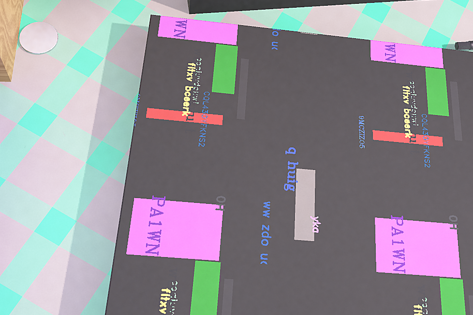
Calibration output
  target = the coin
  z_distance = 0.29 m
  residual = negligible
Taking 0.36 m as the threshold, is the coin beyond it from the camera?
Nope.

